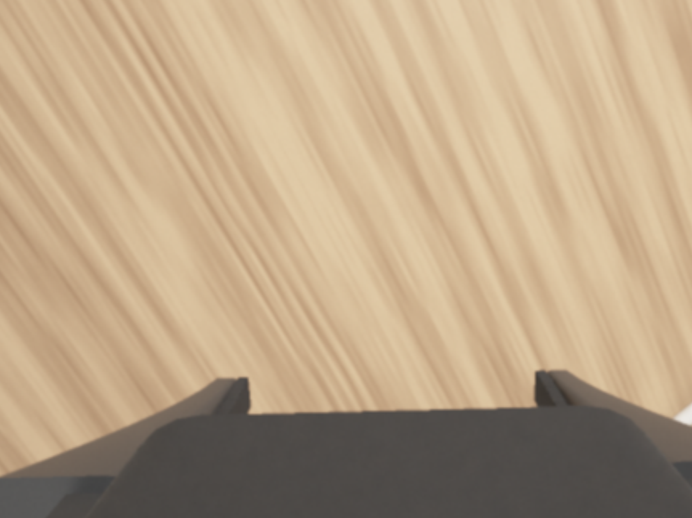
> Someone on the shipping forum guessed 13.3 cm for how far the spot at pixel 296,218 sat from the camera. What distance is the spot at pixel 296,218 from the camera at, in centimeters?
18.5 cm from the camera.
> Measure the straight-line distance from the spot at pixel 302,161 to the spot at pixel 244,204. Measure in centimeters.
My estimate is 2.5 cm.
